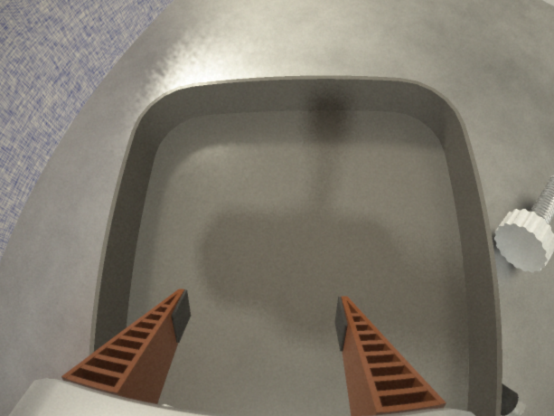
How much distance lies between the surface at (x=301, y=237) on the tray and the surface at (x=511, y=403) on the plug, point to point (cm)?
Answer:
19.7
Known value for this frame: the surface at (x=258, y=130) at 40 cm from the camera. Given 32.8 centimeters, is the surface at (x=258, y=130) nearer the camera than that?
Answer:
no
